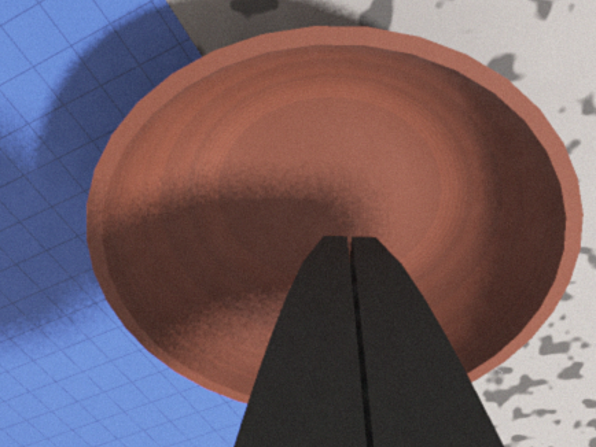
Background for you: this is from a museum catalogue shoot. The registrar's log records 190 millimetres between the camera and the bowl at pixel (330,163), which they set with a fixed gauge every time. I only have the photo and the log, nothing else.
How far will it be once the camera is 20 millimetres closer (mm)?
170
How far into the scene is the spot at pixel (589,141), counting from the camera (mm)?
190
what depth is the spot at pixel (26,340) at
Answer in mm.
244
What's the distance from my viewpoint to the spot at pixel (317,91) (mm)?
175
